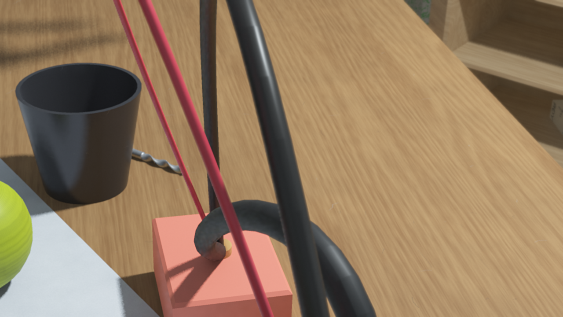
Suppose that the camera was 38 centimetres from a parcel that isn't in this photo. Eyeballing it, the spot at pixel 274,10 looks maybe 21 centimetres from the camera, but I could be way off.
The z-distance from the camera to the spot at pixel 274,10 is 104.9 centimetres.
